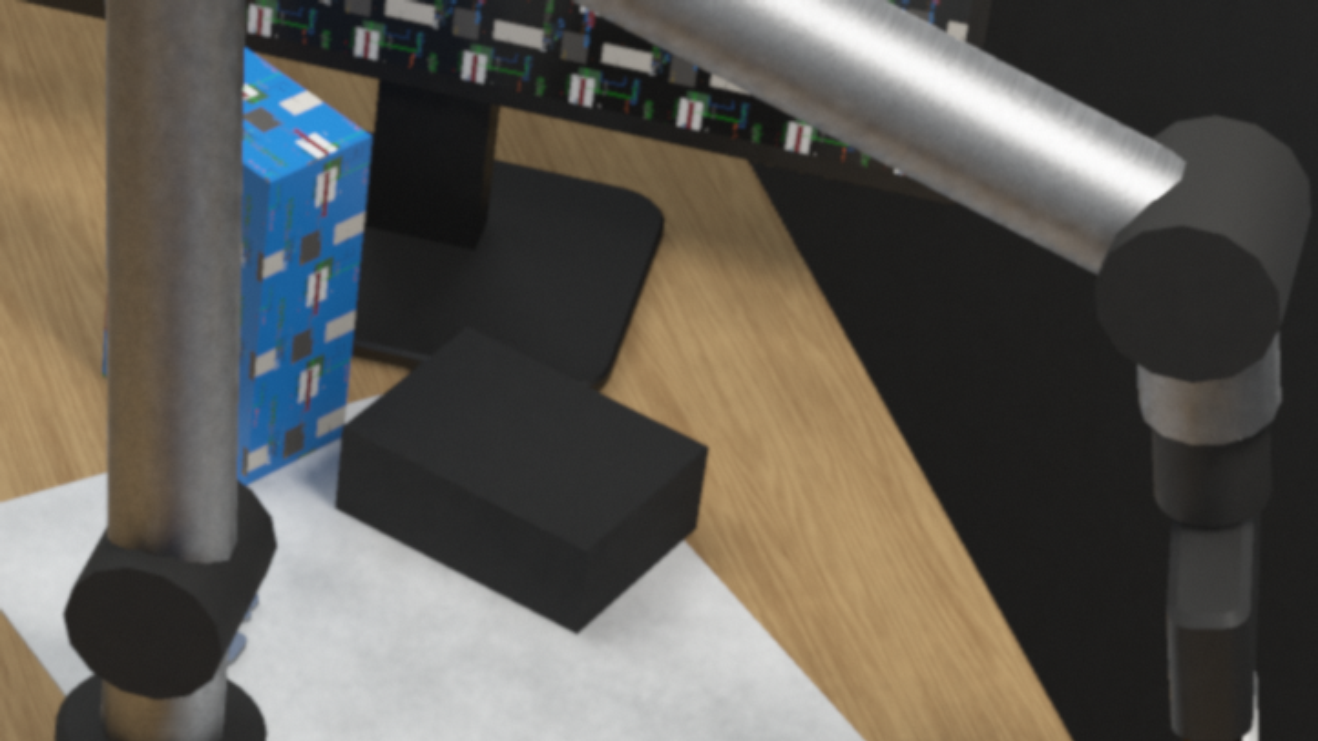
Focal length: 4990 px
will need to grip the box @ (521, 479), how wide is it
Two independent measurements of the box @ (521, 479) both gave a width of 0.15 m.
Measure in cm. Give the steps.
True size ≈ 15.0 cm, as given
Answer: 15.0 cm
